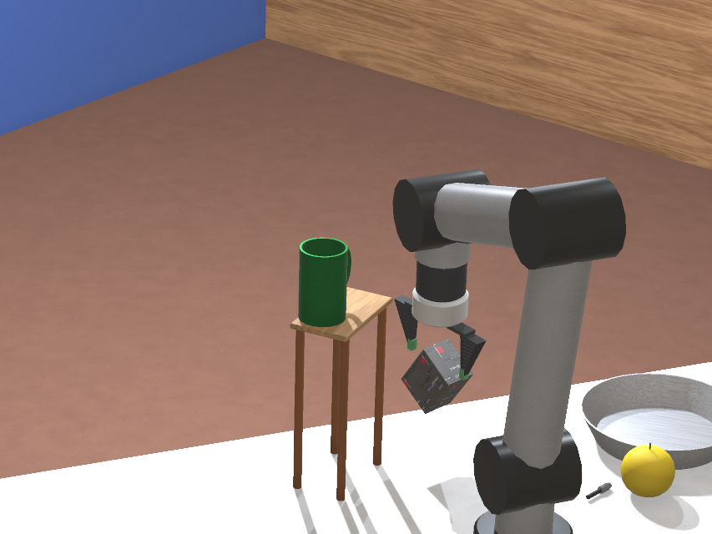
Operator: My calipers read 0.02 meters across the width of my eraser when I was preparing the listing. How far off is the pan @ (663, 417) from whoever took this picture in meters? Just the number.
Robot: 3.53
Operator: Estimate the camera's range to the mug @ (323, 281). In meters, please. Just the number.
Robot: 3.17
